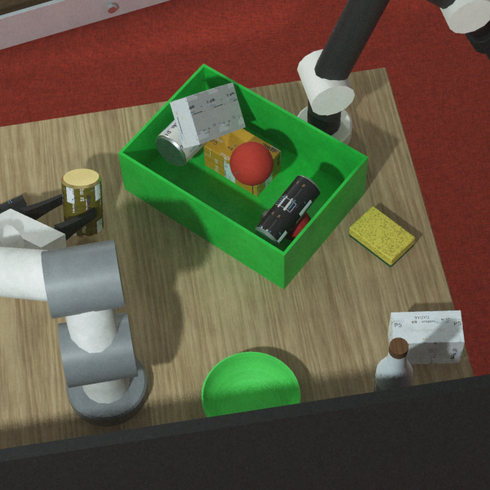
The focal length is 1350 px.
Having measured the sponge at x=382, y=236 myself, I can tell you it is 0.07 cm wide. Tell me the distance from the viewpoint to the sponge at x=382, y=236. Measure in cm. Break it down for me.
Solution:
0.07 cm can't be right, so I'll go by the picture.
Actual size ≈ 7.5 cm
Endpoints: (369, 251), (393, 221)
Size in the image = √((393 − 369)² + (251 − 221)²) = 38 px
Depth = focal length × actual size ÷ size in the image = 1350 × 7.5 ÷ 38 = 266.4 cm
